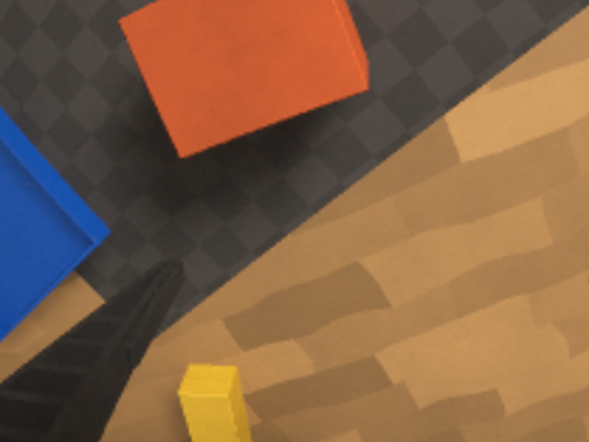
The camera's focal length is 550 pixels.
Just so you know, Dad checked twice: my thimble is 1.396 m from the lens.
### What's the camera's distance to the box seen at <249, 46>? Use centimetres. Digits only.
22.8

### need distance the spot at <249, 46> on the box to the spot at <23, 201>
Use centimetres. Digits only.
24.3

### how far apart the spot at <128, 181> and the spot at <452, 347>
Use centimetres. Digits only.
26.1

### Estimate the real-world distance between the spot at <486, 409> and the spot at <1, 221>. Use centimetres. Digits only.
41.5

